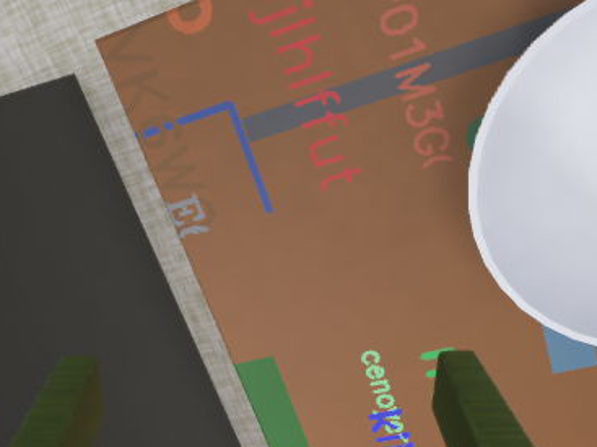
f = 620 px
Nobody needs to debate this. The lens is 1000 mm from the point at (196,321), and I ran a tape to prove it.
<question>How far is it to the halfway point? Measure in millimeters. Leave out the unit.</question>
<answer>500</answer>
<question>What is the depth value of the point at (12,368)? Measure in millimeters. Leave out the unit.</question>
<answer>590</answer>
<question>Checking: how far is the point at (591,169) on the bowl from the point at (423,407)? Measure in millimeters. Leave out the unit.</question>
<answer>131</answer>
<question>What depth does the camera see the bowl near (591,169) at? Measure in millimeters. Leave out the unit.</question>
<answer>247</answer>
